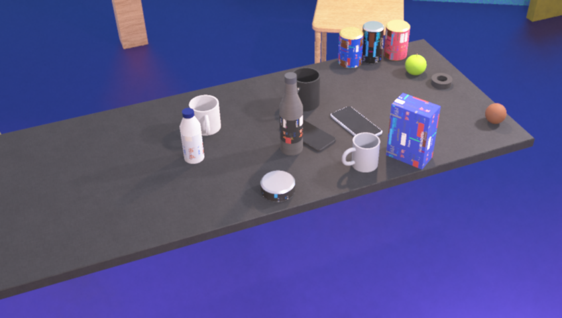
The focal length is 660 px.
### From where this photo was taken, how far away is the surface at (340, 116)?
1.88 meters

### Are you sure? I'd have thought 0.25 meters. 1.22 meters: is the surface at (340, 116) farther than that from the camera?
yes

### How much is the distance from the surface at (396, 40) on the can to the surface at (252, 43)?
2.05 meters

